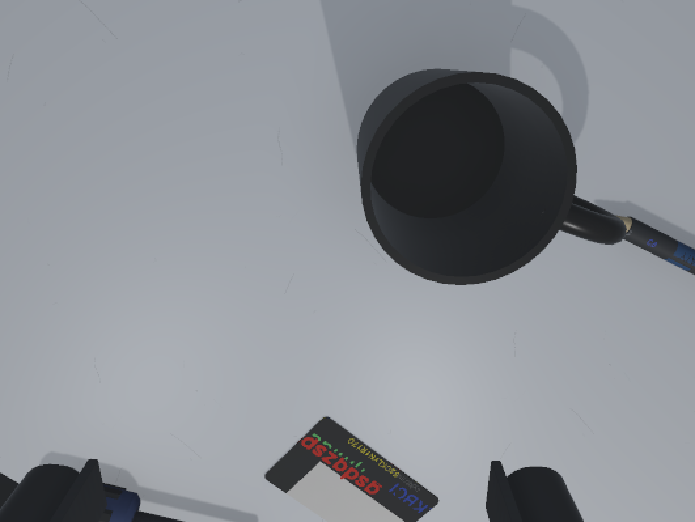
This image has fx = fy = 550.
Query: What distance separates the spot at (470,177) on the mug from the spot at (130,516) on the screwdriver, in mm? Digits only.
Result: 245
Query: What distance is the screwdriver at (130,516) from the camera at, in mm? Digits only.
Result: 289
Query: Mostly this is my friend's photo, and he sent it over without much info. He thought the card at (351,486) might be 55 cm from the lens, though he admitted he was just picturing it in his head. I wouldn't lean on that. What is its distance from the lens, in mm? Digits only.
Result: 306
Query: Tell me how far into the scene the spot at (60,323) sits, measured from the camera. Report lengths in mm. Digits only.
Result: 273
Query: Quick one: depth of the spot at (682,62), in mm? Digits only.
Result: 232
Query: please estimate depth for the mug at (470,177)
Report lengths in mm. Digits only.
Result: 244
